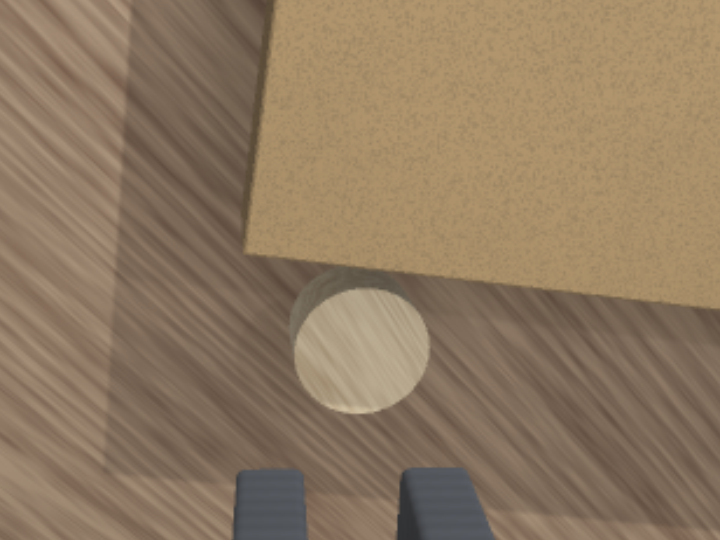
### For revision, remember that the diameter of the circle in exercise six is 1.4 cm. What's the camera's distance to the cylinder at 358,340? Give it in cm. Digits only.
27.7

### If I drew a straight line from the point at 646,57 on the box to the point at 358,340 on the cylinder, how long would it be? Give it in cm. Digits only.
11.9

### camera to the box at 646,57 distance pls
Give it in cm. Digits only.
23.3

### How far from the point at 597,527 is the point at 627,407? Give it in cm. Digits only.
5.8

